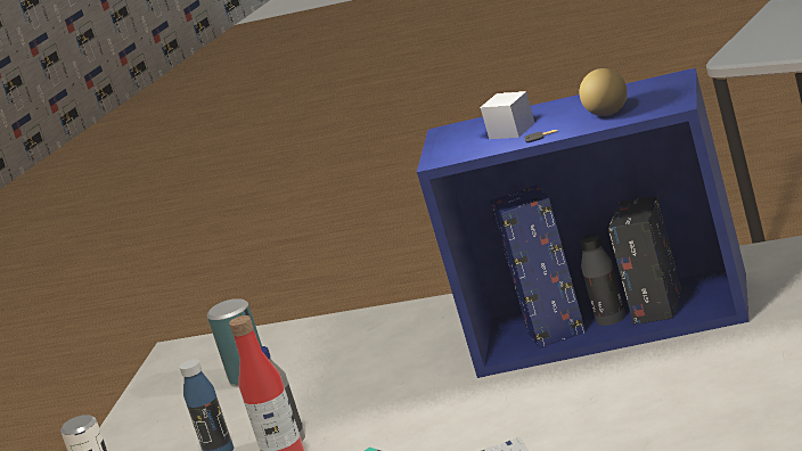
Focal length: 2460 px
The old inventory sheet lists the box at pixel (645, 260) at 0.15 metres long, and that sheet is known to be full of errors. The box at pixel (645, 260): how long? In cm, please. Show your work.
Depth ~ 353.0 cm
Opposite edges: (629, 200), (660, 319)
Apparent span = sqrt((660 - 629)**2 + (319 - 200)**2) = 123 px
Actual span = depth * apparent span / focal length = 353.0 * 123 / 2460 = 17.6 cm
